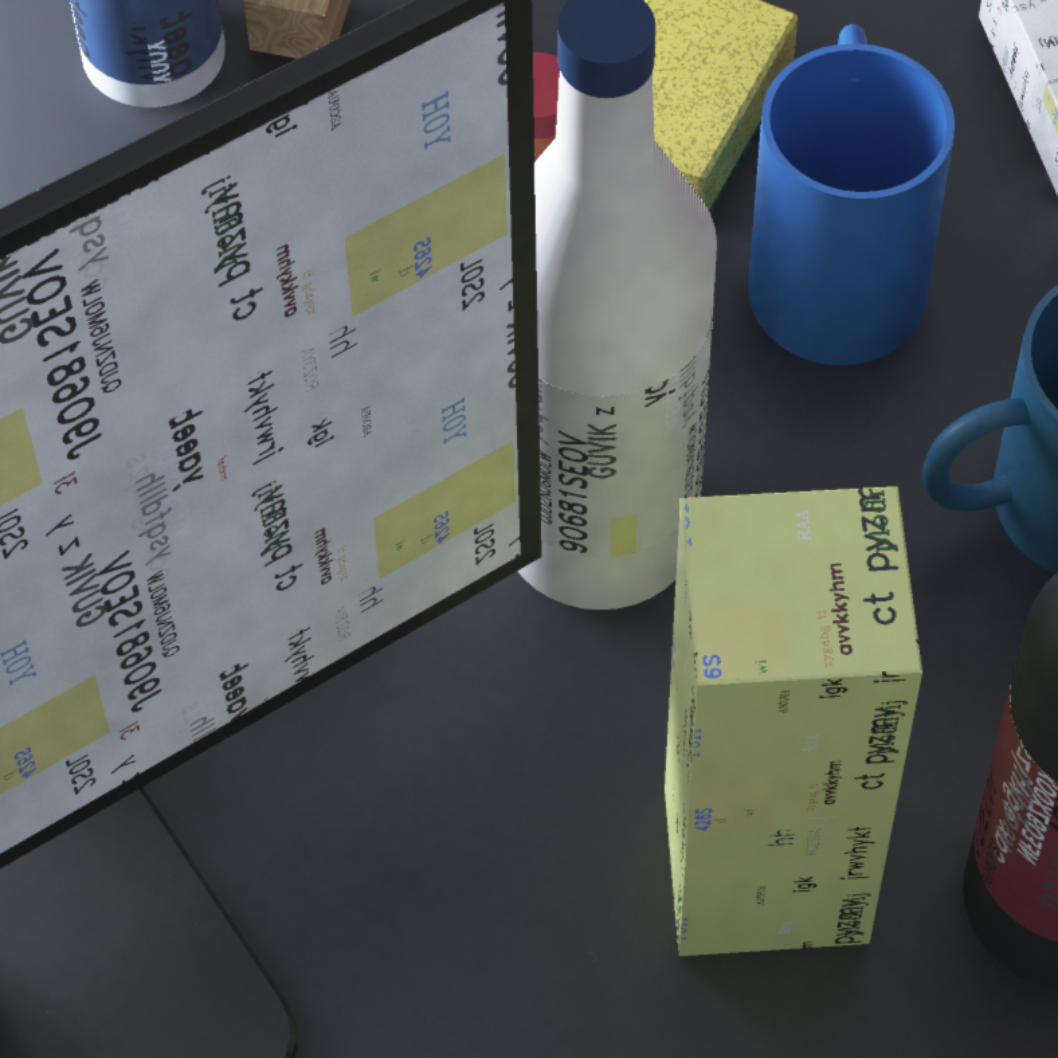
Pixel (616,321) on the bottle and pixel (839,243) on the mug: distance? Roughly 17.6 centimetres.
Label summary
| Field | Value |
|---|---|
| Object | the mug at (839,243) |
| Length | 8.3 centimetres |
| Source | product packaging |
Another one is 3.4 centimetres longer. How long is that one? That would be 11.7 centimetres.
